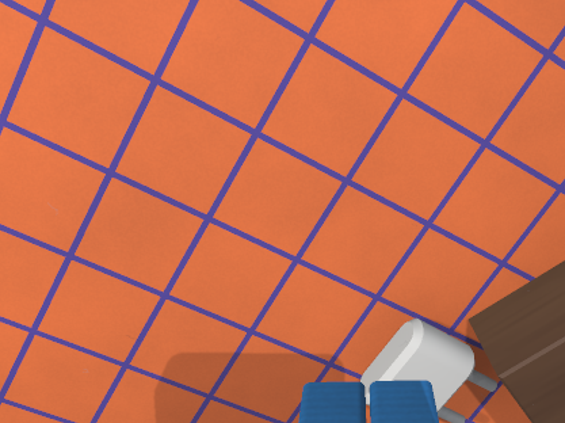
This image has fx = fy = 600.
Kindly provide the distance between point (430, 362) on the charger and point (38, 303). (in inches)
5 inches.

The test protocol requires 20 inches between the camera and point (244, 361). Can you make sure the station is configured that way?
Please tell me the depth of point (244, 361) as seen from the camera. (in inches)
9 inches.

